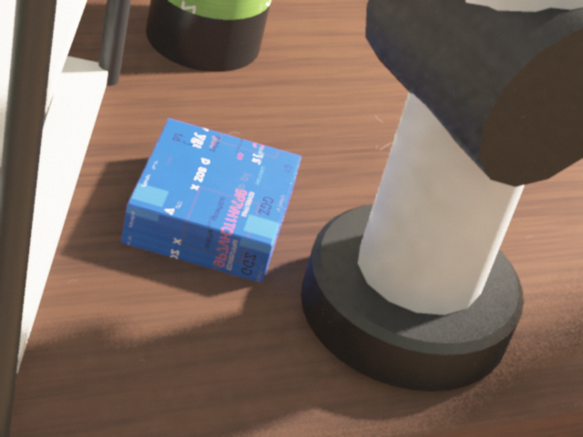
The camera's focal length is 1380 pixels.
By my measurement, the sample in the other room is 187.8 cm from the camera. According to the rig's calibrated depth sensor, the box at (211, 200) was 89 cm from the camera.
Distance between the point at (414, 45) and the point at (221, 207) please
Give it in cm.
I get 20.3 cm.
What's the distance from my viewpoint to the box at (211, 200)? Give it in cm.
The camera is 89 cm from the box at (211, 200).
